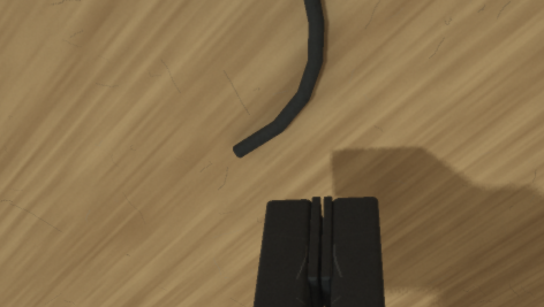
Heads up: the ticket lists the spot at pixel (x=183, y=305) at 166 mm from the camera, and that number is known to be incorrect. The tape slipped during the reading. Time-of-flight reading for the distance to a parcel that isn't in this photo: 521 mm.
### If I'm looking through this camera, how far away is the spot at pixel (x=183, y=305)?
About 242 mm.

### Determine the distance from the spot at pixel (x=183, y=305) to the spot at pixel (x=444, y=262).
It comes to 100 mm.

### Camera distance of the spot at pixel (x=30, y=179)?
210 mm from the camera.

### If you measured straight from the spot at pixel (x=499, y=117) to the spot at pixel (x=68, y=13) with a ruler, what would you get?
122 mm or so.

